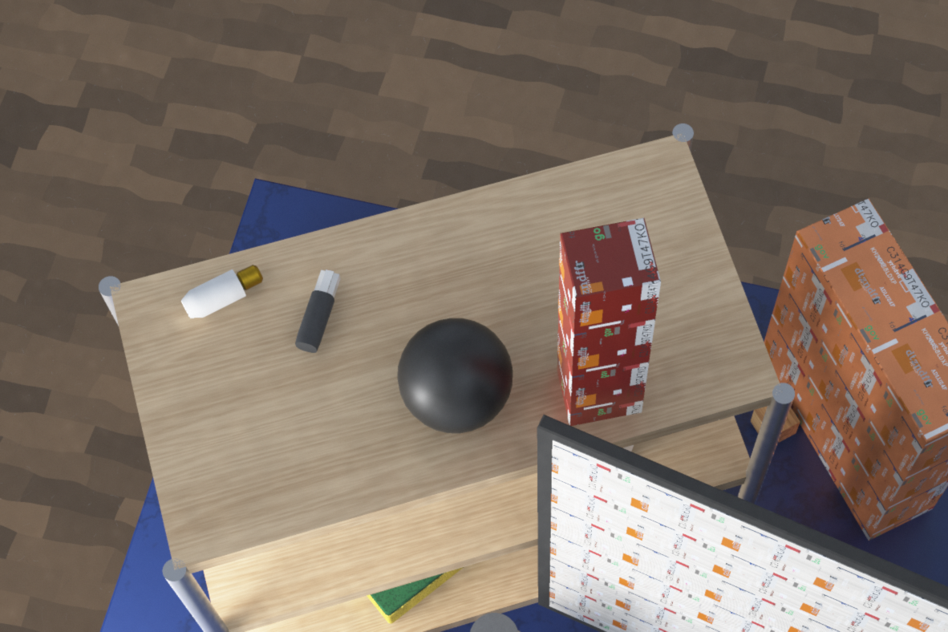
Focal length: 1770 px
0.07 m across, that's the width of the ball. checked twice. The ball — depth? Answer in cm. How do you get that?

Physical span ≈ 7.0 cm, as given
Endpoints: (397, 375), (512, 375)
Span in pixels = 512 - 397 = 115 px
Depth = focal length × physical span / span in pixels = 1770 × 7.0 / 115 = 107.7 cm
